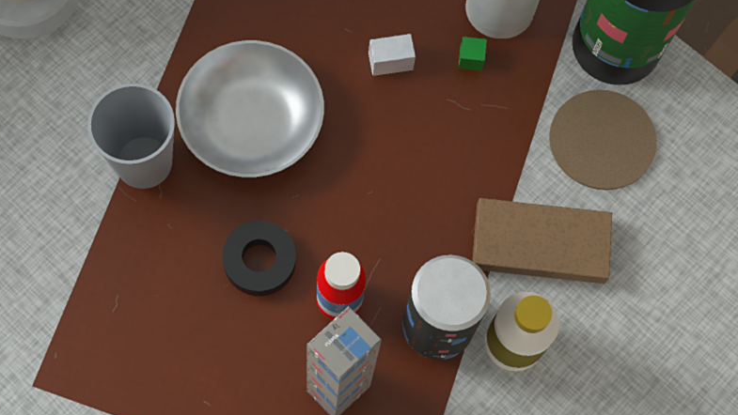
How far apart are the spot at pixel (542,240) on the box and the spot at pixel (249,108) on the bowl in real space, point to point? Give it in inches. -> ~12.2 inches
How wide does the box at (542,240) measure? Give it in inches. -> ~2.7 inches
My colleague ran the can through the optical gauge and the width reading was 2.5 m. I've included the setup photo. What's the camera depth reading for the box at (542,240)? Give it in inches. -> ~47.8 inches
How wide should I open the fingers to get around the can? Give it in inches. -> It looks closer to 2.5 inches, so I'd double-check that 2.5 m.
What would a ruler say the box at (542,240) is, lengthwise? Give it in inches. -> ~4.9 inches
